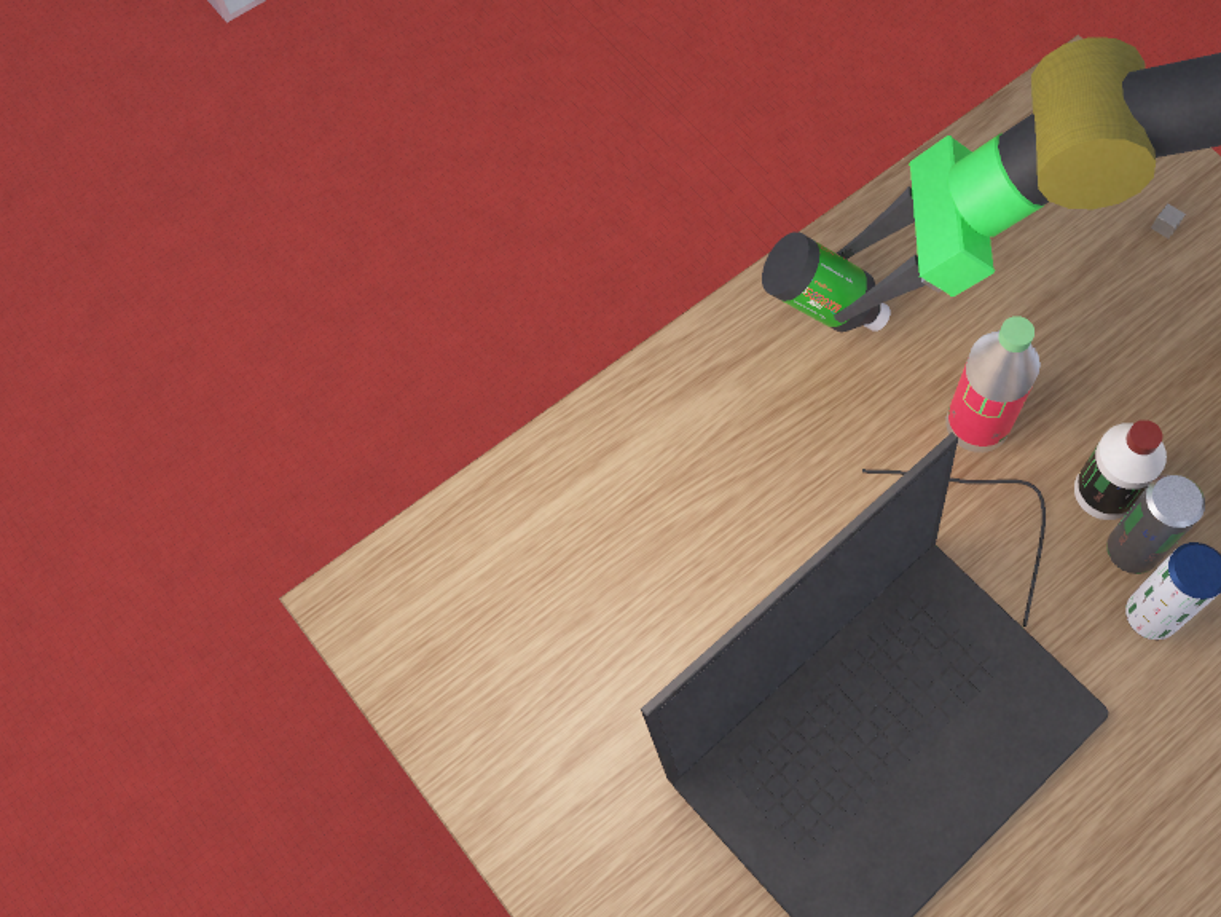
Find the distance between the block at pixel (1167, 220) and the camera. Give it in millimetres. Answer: 1393
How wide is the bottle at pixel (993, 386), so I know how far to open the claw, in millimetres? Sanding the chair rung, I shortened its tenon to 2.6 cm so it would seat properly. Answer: 62
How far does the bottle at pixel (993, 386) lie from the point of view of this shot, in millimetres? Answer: 1188
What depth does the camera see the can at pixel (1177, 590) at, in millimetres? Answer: 1124
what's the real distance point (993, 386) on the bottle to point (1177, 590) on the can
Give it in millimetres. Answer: 246
